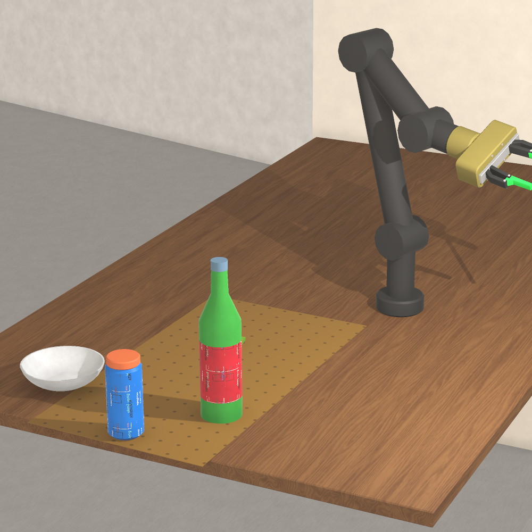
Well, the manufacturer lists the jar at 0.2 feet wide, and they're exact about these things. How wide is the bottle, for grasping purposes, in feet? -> For the bottle, the width is 0.2 feet.
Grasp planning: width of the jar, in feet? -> Edge to edge, the jar spans 0.2 feet.
